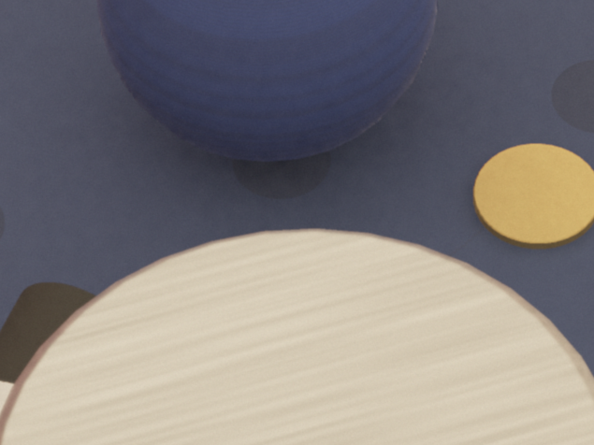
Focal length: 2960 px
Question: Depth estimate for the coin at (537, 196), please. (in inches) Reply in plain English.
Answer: Relative to the camera, the coin at (537, 196) sits at a depth of 19.5 in.

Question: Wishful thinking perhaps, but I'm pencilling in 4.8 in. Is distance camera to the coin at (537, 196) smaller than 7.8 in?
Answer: No

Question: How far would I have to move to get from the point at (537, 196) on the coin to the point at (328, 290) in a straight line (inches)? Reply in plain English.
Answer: Taking depth into account, the point at (537, 196) on the coin and the point at (328, 290) are 5.7 in apart.

